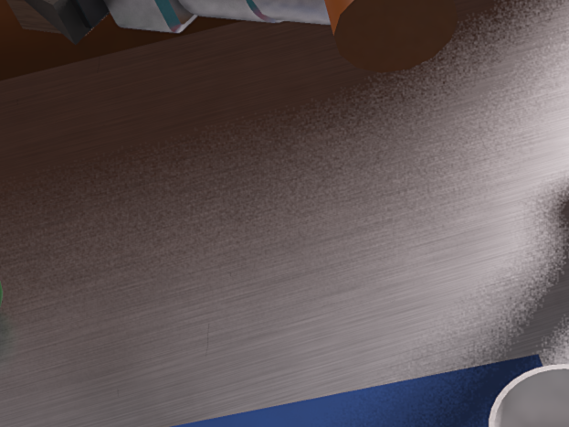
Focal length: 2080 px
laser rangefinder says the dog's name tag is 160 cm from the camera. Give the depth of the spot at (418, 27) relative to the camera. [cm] 97.6 cm
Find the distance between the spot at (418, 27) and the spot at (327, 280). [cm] 33.9 cm
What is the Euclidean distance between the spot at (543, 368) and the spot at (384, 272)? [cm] 19.7 cm
